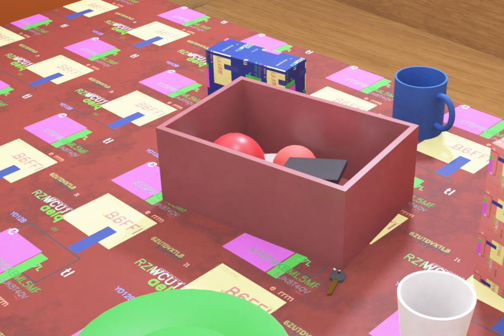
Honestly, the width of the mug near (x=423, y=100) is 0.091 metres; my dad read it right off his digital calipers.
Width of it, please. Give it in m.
0.091 metres

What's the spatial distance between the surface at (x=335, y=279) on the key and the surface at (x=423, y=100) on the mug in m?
0.371 metres

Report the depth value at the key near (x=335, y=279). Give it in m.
0.972 metres

